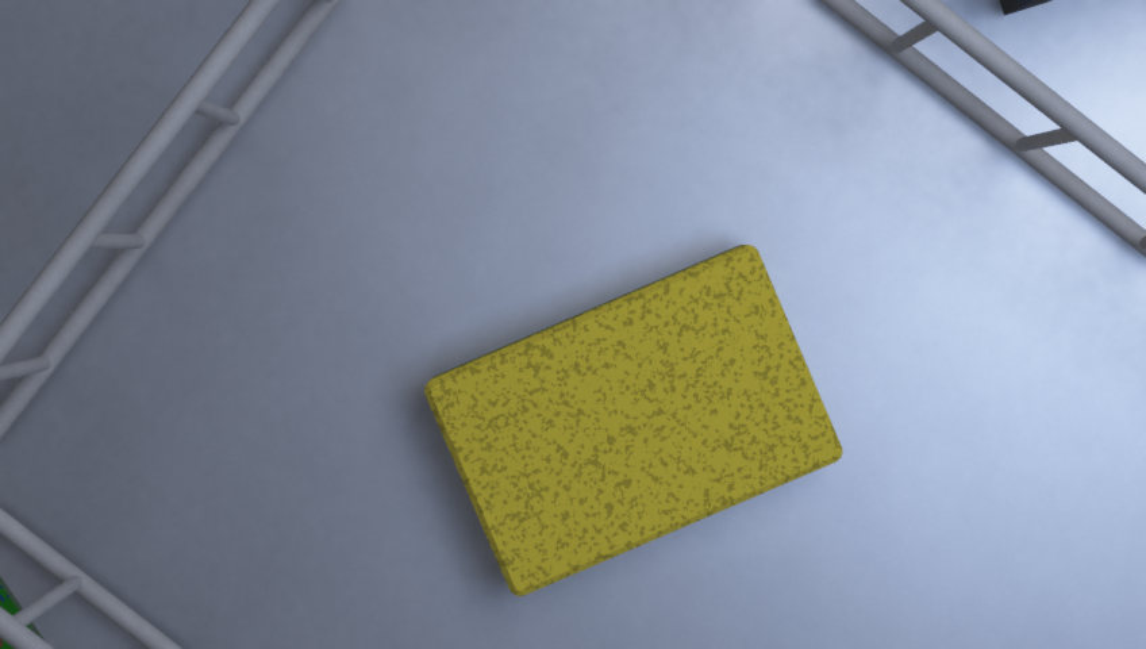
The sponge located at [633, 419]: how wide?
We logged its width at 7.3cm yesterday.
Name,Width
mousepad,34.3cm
The sponge located at [633, 419] has a width of 7.3cm.
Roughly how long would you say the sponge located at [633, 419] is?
Along its longest axis, the sponge located at [633, 419] measures 11.2cm.
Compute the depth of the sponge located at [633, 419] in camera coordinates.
The range from the camera to the sponge located at [633, 419] is 69.1cm.
